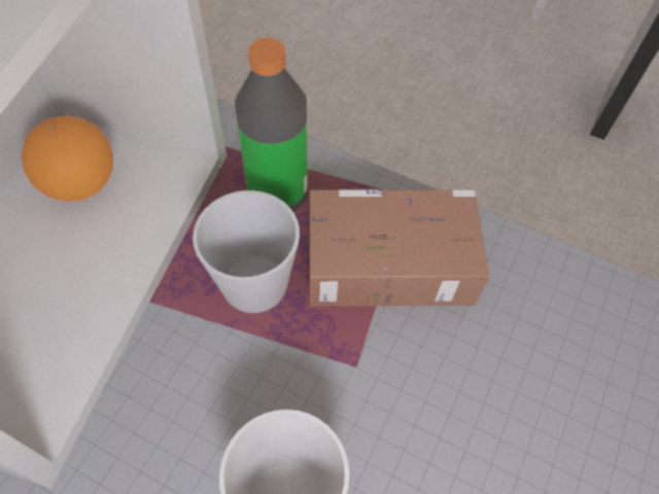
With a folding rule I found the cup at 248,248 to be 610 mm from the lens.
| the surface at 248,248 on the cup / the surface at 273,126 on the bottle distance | 133 mm |
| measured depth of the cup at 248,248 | 610 mm |
